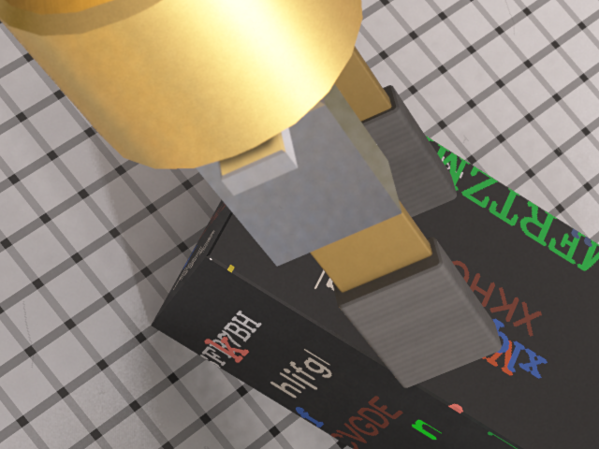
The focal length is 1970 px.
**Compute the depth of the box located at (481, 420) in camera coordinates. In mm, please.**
667 millimetres

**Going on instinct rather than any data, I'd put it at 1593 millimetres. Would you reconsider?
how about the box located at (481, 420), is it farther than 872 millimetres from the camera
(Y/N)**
N

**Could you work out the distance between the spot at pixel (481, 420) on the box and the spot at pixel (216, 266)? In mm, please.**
103 millimetres

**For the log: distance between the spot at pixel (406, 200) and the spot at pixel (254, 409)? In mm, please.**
261 millimetres

